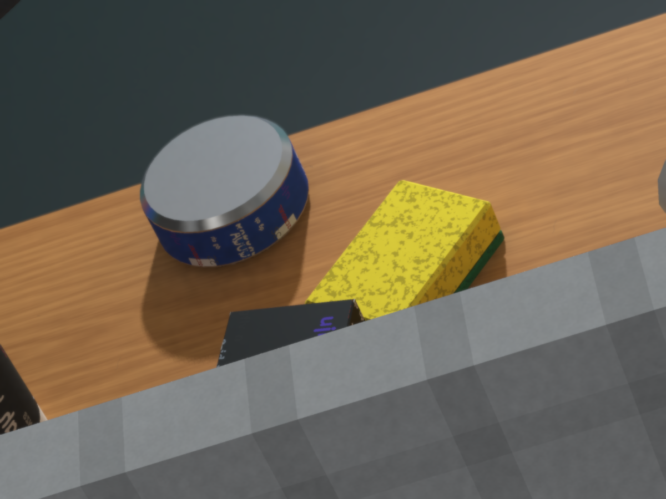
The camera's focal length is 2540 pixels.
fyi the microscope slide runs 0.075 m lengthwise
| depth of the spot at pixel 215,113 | 2.64 m |
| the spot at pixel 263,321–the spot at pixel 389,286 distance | 0.08 m |
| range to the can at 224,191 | 1.31 m |
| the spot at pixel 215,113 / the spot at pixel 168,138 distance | 0.05 m |
